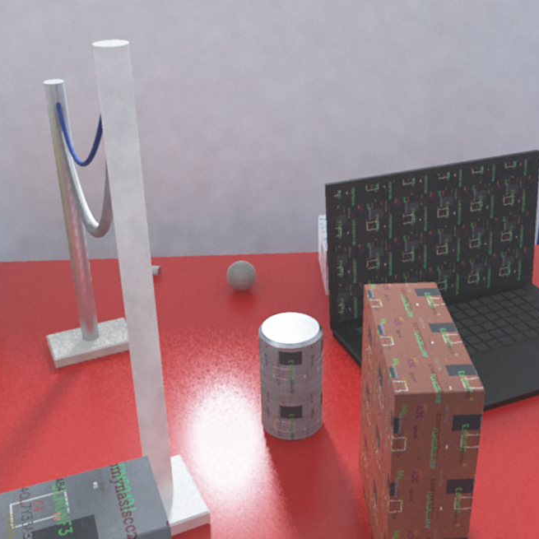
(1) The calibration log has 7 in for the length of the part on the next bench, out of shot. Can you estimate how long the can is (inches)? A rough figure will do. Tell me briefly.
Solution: 5 in, roughly.
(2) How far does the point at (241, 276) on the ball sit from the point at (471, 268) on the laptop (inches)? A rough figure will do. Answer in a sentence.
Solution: It's about 13 in.
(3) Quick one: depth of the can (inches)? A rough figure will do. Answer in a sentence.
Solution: The depth is 30 in.
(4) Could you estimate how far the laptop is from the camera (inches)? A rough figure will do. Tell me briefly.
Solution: 41 in or so.
